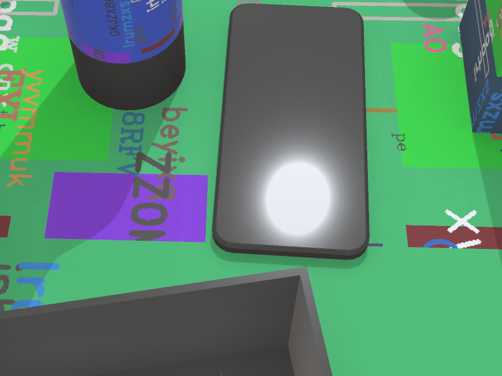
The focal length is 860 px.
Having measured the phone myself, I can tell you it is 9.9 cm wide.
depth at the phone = 58.7 cm
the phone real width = 9.9 cm
